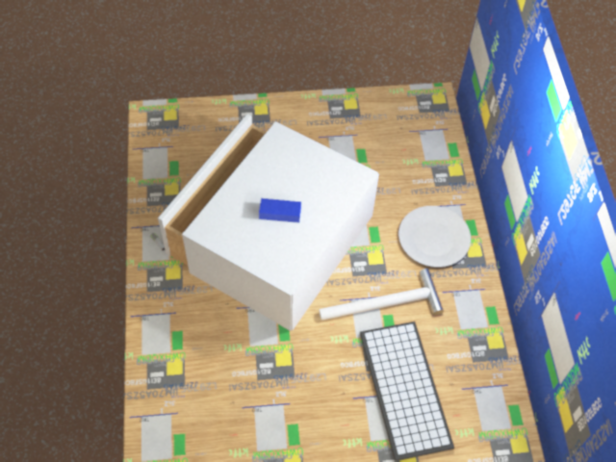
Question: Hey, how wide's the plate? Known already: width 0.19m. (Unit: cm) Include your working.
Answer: Real size ≈ 19.0 cm, as given
So the width is 19.0 cm.
